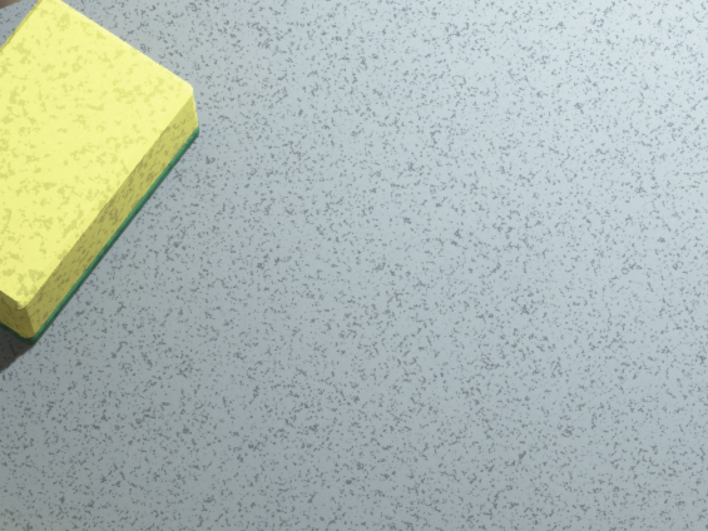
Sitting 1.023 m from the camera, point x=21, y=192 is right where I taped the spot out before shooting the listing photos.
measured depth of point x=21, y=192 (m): 1.023
